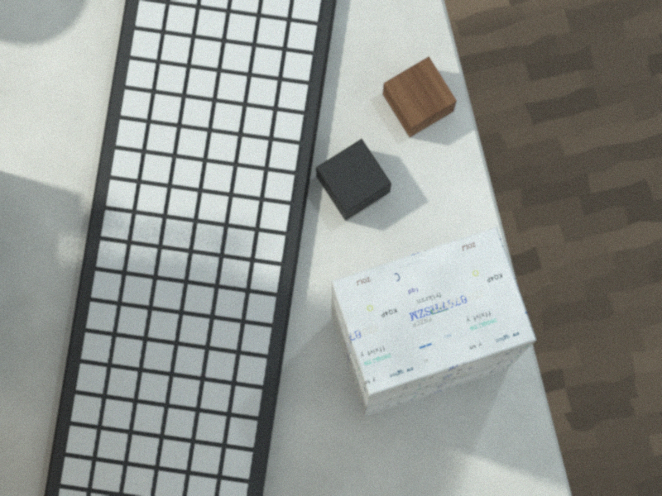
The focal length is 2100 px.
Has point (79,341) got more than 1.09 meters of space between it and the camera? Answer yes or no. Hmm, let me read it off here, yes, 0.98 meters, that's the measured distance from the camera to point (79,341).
No

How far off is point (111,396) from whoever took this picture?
Roughly 0.98 meters

